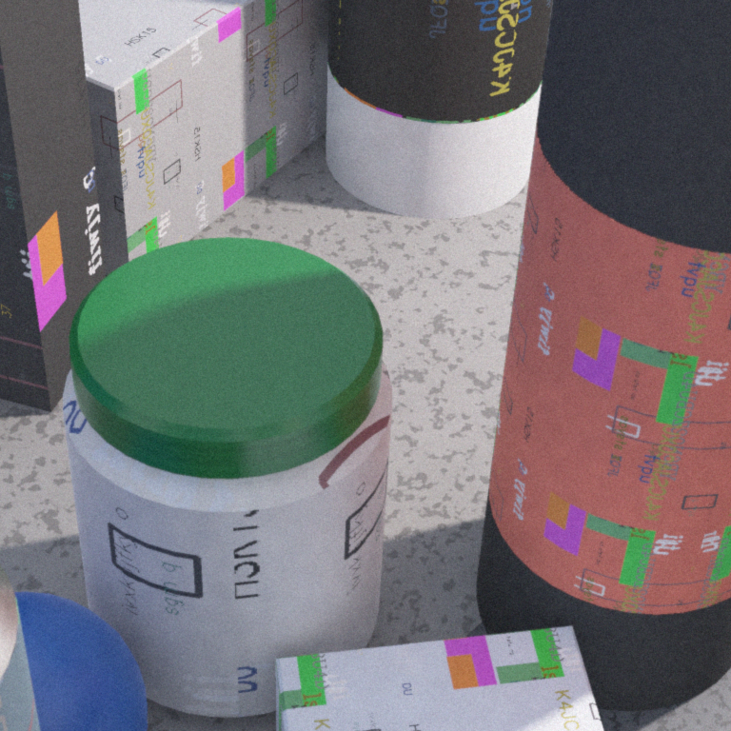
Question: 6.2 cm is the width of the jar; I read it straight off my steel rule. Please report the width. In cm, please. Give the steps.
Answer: Actual size ≈ 6.2 cm (your figure)
There's nothing to calculate: the width is 6.2 cm.
